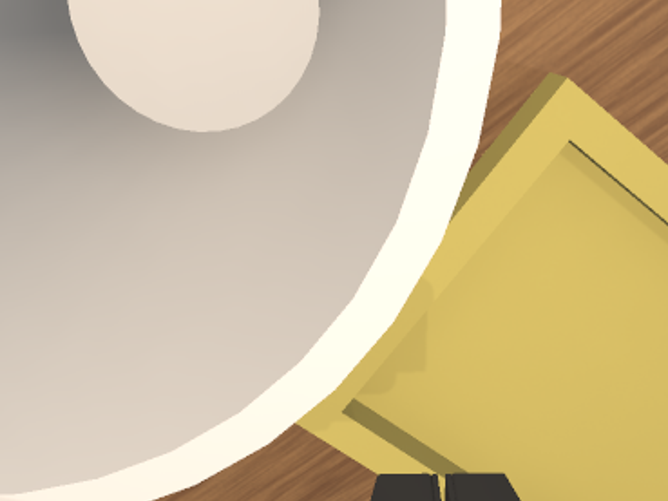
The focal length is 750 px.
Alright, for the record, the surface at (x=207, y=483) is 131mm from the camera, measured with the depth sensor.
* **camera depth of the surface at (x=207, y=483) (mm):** 131
